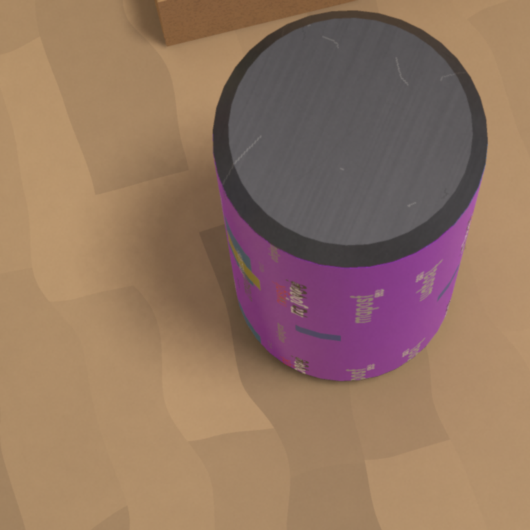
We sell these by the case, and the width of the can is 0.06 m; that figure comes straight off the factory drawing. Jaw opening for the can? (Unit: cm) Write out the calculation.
Real size = 6.0 cm (given)
No estimate is needed, so the answer is 6.0 cm.
